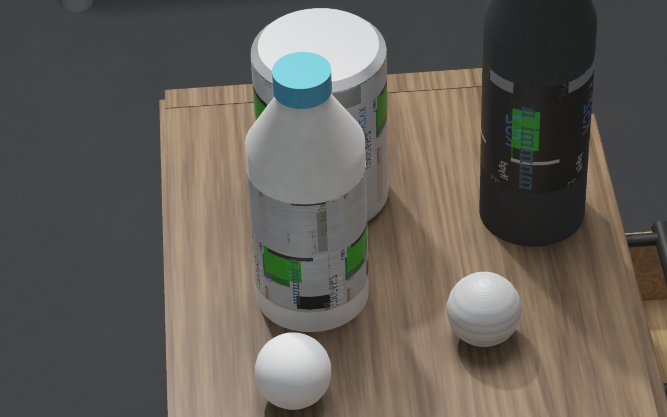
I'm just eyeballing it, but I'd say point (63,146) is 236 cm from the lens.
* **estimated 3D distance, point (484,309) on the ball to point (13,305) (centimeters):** 68
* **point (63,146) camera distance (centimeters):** 190
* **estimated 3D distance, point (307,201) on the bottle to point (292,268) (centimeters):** 5
